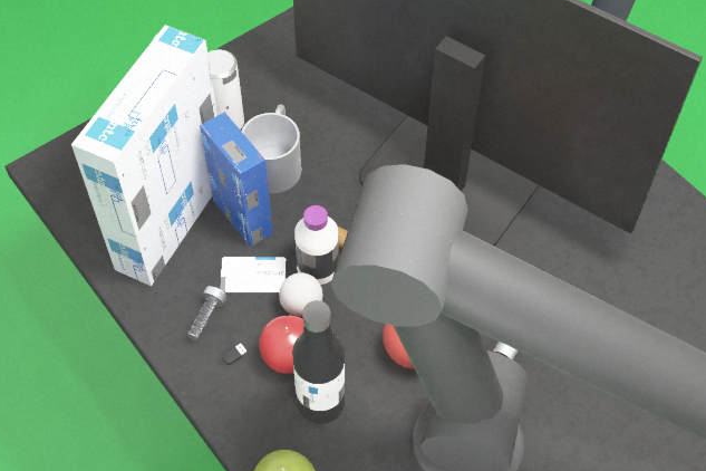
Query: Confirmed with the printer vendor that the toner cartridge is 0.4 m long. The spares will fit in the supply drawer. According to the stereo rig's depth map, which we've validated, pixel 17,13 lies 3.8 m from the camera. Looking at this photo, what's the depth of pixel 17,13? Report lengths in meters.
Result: 3.8 m
